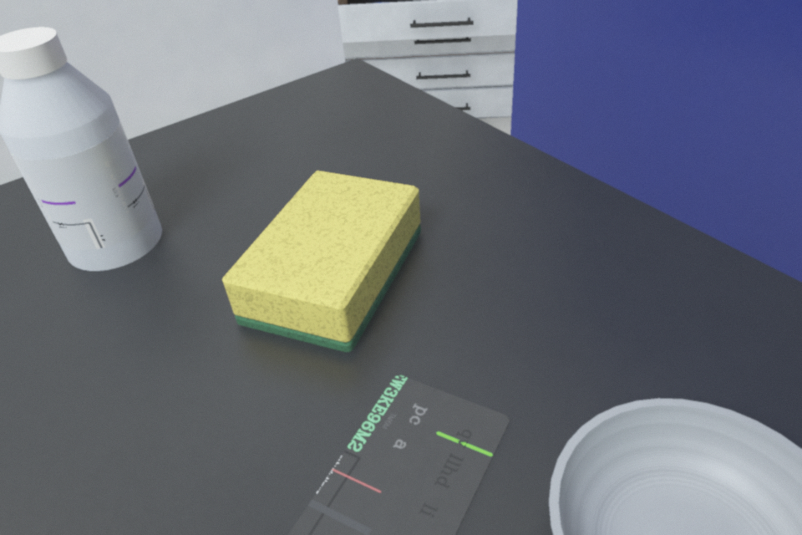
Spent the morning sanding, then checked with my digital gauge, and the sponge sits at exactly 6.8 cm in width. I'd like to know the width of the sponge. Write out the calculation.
Physical span = 6.8 cm (from the question)
There's nothing to calculate: the width is 6.8 cm.
